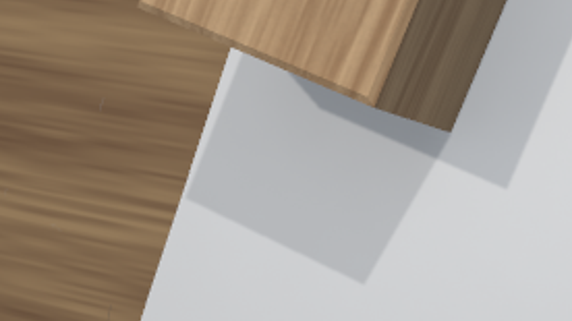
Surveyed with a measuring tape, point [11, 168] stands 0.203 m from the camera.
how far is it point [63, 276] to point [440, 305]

around 0.082 m

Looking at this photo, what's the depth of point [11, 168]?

0.203 m

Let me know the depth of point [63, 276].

around 0.197 m

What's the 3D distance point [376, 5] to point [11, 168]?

around 0.114 m

